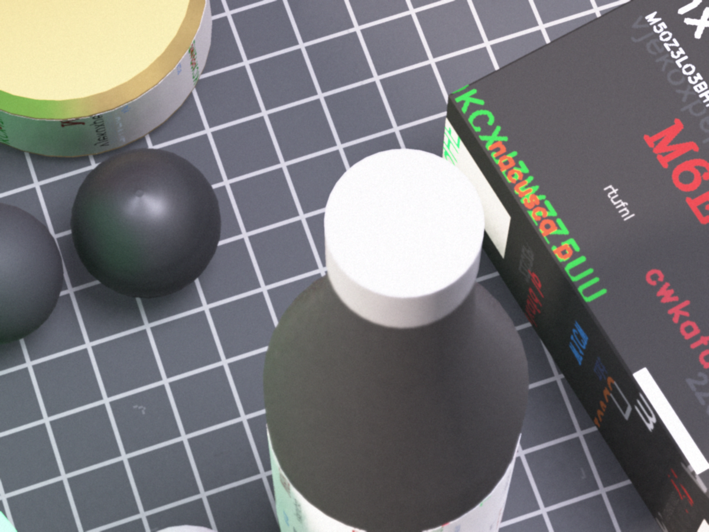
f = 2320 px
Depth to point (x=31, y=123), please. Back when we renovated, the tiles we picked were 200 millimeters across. 669 millimeters
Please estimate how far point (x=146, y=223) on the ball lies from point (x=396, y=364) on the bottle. 190 millimeters
